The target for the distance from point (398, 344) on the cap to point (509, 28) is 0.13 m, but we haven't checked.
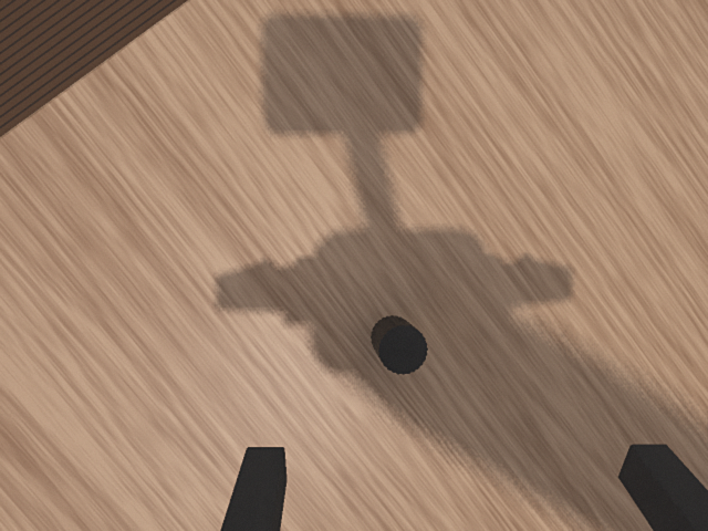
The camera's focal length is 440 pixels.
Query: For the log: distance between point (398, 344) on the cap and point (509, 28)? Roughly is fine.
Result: 0.15 m
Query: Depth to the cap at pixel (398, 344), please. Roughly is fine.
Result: 0.17 m
